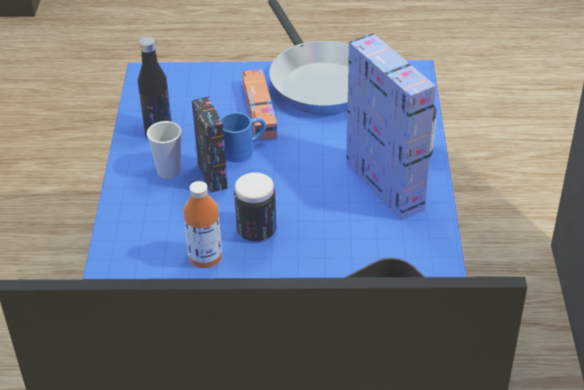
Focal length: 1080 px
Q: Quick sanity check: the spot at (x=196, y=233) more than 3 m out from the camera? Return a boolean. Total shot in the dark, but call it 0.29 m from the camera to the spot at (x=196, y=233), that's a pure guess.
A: False.
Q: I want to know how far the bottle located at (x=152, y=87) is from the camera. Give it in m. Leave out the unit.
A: 2.17
